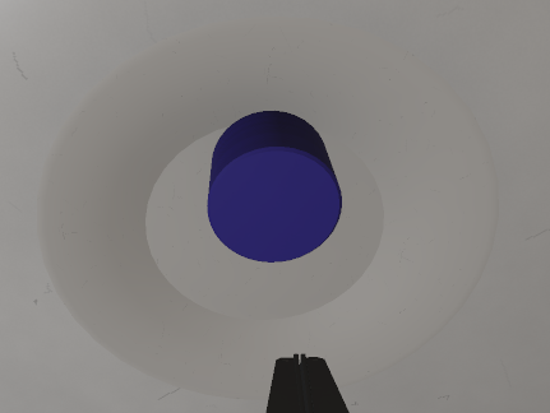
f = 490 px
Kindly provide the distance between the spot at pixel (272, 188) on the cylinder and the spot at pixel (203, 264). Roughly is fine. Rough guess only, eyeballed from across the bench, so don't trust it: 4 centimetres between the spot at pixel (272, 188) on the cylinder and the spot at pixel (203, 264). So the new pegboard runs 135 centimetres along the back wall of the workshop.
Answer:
roughly 7 centimetres
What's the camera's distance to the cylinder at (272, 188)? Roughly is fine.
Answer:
roughly 15 centimetres
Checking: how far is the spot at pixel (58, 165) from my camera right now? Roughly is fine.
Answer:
roughly 16 centimetres
